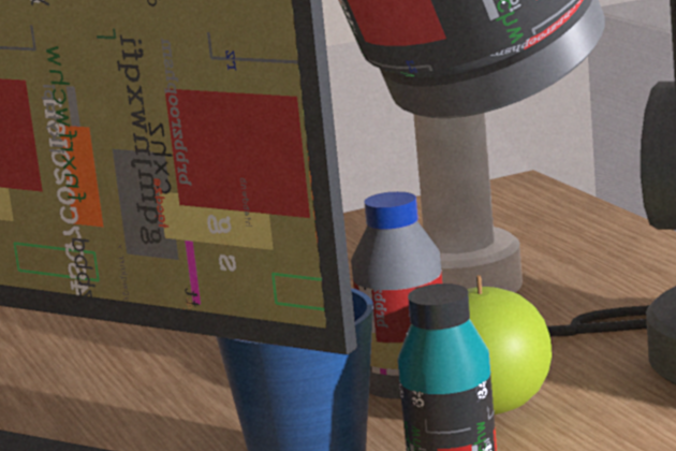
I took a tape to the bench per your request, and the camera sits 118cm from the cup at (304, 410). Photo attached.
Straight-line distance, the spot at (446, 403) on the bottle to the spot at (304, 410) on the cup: 10.1cm.
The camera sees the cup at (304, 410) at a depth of 118cm.
